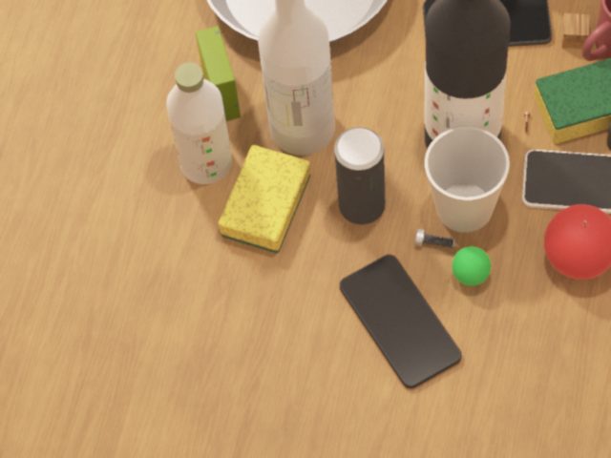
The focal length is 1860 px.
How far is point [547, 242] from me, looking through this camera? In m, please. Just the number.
2.02
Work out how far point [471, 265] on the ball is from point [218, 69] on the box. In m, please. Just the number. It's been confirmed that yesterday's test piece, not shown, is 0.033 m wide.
0.37
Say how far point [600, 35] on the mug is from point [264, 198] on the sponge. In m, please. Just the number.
0.42
